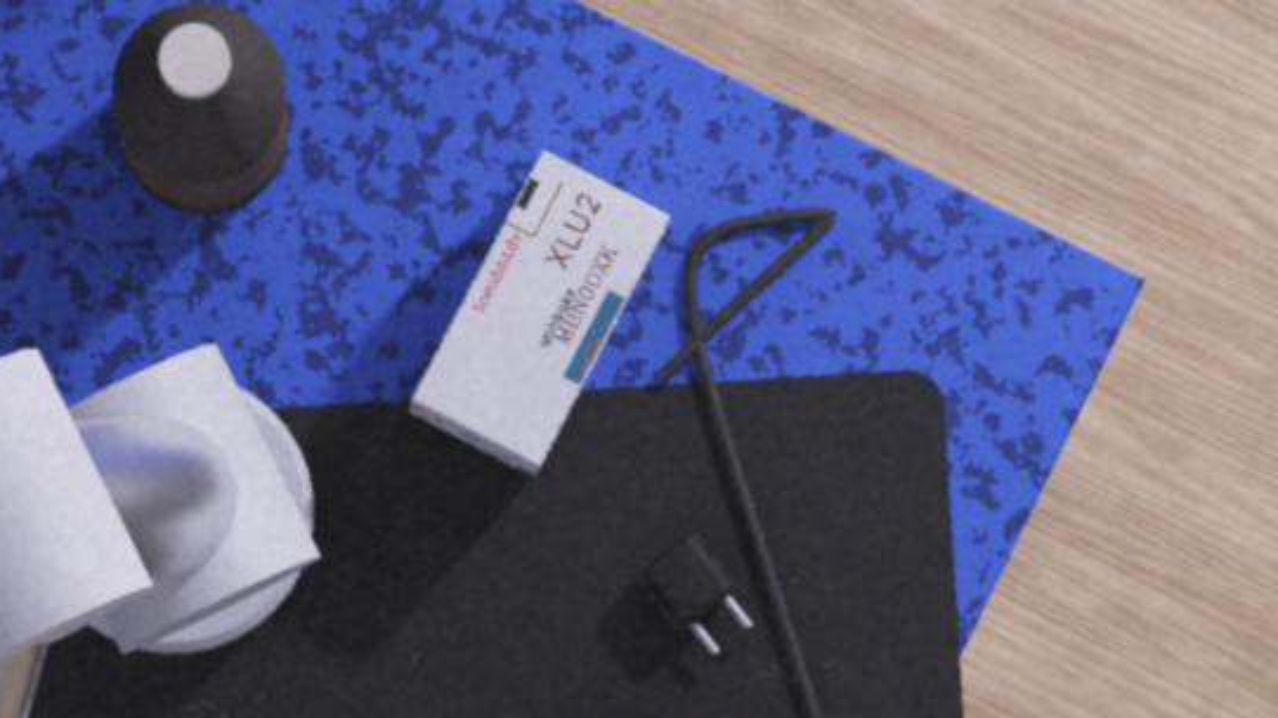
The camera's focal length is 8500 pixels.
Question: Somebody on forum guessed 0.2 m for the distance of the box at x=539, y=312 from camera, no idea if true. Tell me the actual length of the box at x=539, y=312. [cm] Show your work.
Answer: Distance: about 381.0 cm
Endpoints: (470, 443), (606, 184)
Apparent size = sqrt((606 - 470)^2 + (443 - 184)^2) = 293 px
Real size = distance * apparent size / focal length = 381.0 * 293 / 8500 = 13.1 cm
